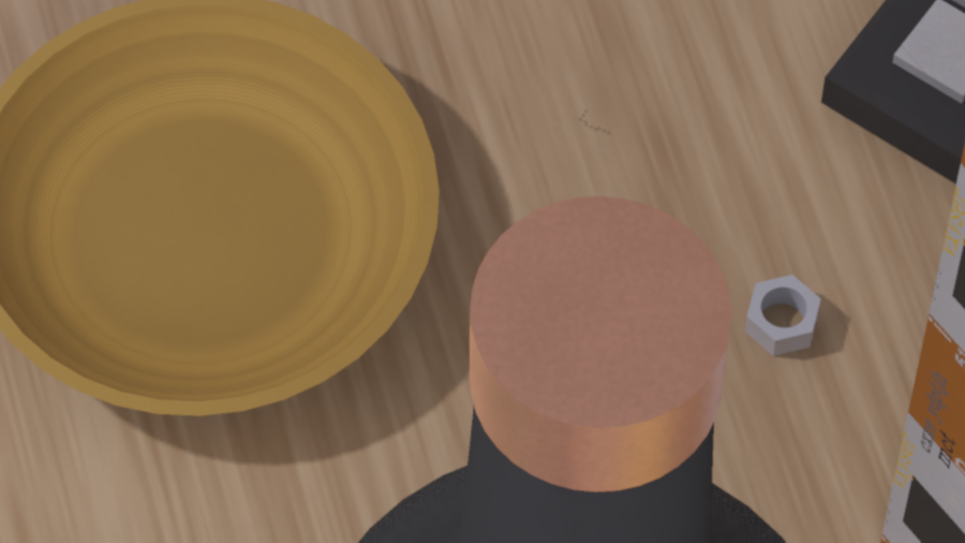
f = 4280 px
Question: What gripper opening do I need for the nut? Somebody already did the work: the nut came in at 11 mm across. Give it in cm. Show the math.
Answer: Real size = 1.1 cm (as stated)
Answer: 1.1 cm
